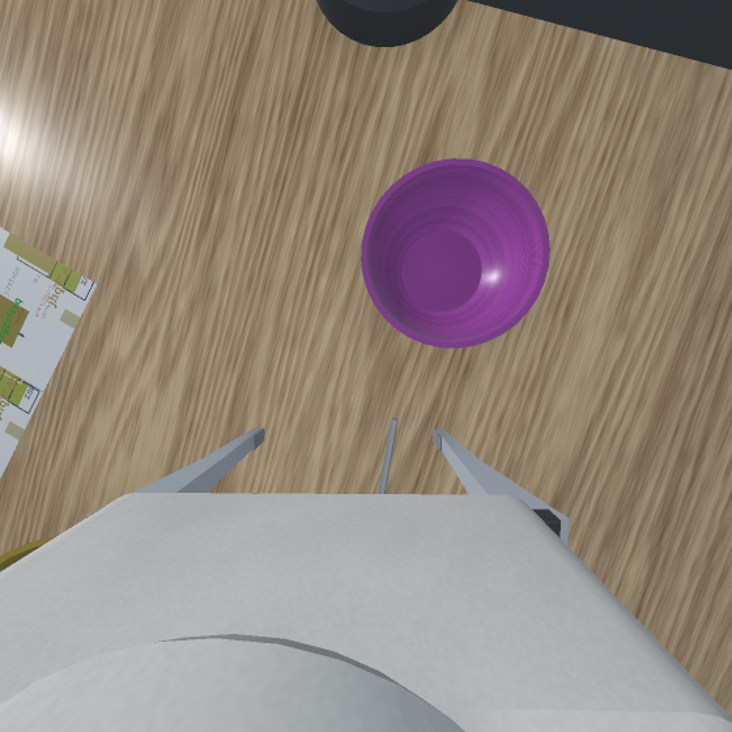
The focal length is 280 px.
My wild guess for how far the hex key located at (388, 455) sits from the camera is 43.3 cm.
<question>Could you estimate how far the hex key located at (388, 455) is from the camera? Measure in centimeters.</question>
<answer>17.1 cm</answer>
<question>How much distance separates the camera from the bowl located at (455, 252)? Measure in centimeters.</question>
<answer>16.3 cm</answer>
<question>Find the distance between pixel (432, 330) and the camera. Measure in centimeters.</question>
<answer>15.4 cm</answer>
